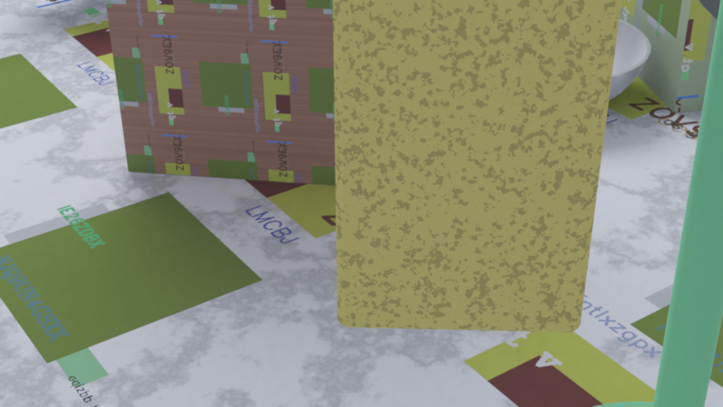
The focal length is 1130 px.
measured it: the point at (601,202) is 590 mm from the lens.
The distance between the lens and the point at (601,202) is 590 mm.
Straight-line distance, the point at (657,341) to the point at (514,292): 273 mm.
